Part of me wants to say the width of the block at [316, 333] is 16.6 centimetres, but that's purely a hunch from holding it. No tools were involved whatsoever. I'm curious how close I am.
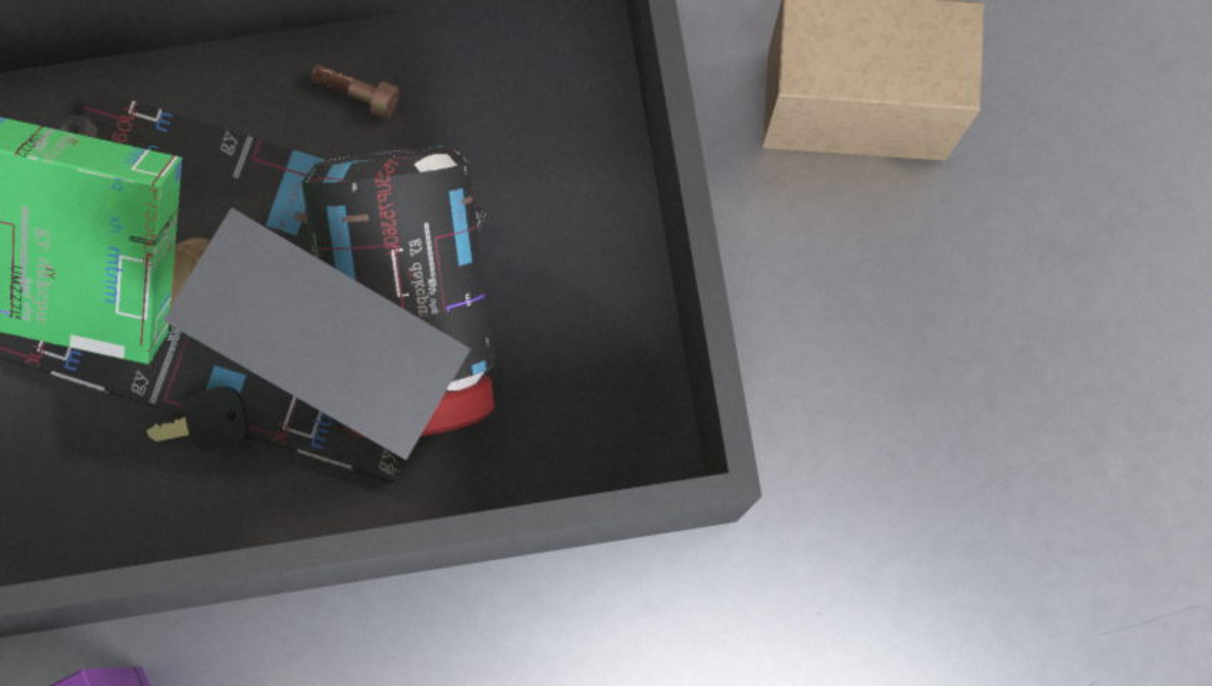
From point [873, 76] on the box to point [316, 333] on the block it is 25.2 centimetres.
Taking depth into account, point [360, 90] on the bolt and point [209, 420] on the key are 15.9 centimetres apart.
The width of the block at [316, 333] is 4.5 centimetres.
